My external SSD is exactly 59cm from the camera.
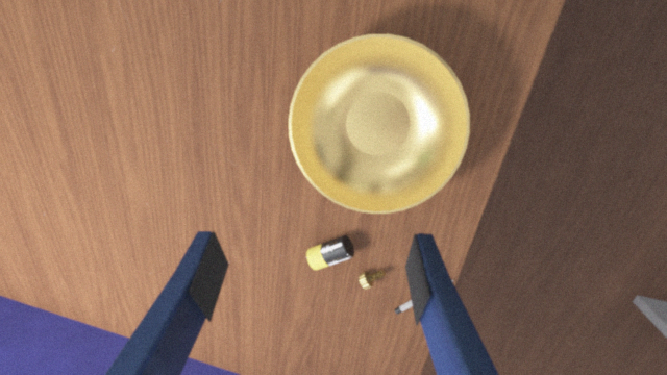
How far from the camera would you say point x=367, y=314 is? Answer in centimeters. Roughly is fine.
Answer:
48cm
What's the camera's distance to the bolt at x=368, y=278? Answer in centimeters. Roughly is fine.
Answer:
43cm
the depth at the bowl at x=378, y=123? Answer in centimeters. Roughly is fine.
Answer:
35cm
